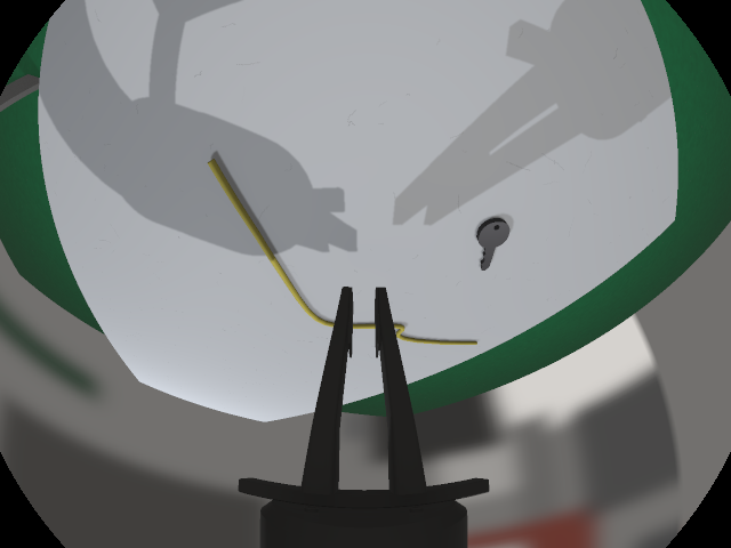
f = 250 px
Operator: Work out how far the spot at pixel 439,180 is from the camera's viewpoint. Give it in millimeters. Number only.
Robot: 117
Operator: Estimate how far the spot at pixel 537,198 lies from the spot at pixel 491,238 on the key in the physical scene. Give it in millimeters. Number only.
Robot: 39
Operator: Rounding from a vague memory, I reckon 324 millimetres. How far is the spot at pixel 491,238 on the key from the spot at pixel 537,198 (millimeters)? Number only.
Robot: 39
